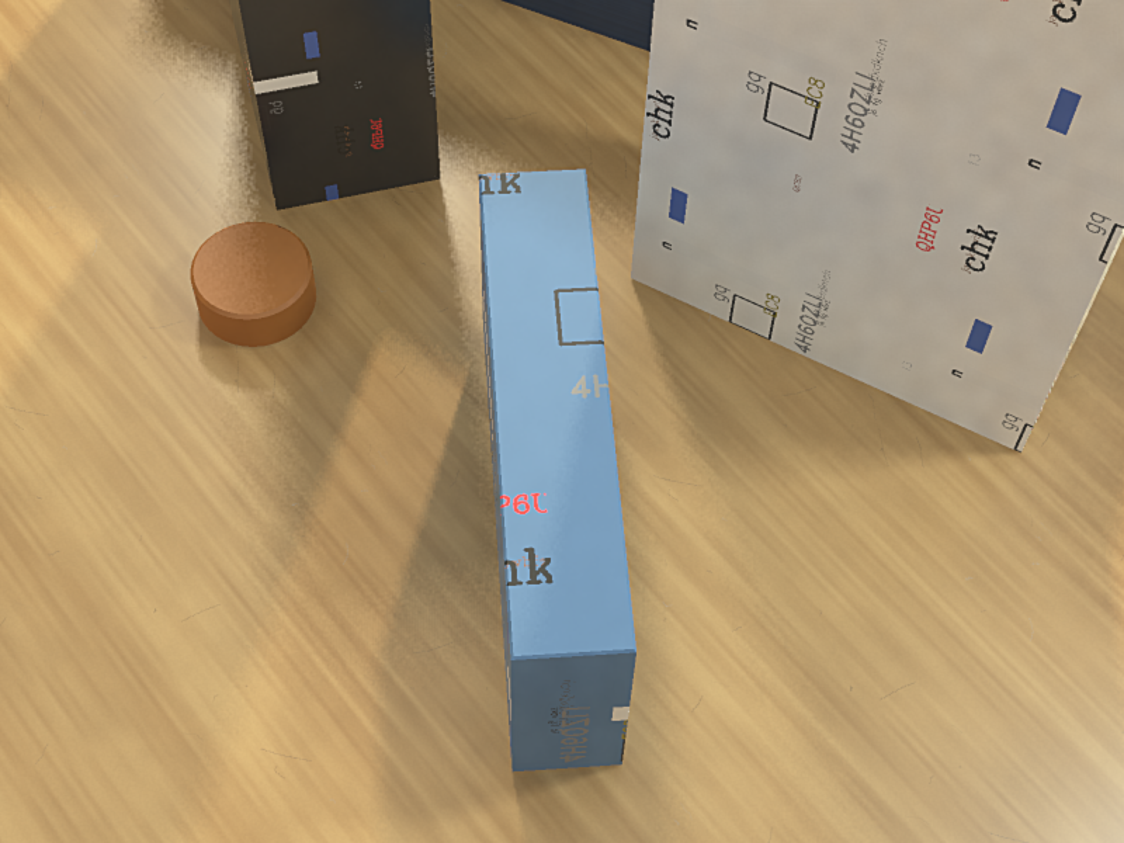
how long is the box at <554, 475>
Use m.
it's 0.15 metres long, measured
0.15 metres
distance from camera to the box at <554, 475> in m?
0.423 metres
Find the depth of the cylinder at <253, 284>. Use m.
0.514 metres
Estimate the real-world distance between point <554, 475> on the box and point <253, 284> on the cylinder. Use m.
0.134 metres
